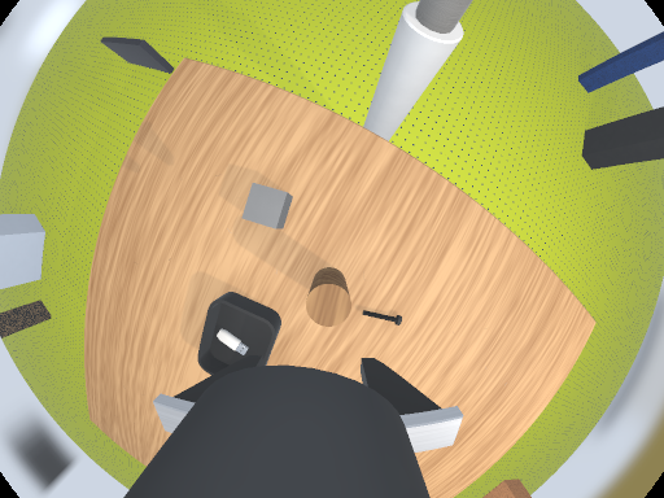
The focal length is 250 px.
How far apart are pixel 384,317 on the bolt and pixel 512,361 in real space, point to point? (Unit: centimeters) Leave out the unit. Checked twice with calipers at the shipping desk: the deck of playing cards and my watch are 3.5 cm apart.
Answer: 23.7
